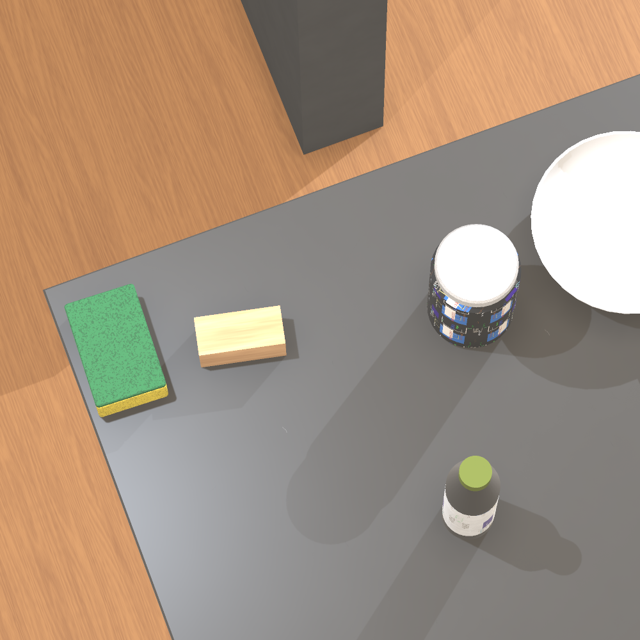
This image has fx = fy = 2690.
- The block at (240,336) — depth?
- 8.6 feet.
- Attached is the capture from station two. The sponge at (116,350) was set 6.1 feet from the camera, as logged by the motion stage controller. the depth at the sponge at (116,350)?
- 6.1 feet.
